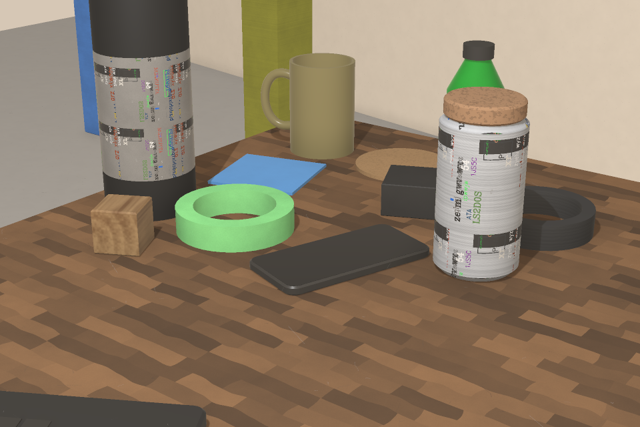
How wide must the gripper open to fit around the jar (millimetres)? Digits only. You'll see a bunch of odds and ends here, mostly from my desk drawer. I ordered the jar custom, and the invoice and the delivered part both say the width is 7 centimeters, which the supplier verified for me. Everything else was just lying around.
70
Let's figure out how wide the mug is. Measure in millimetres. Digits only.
110
